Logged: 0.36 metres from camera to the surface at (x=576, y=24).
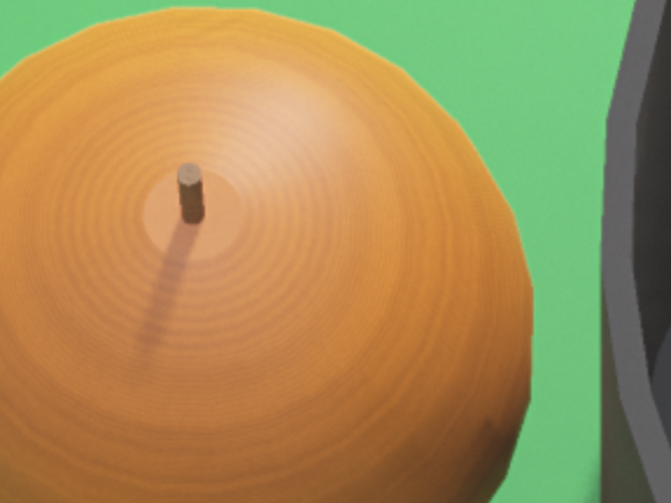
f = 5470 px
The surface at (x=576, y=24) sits 0.36 metres from the camera.
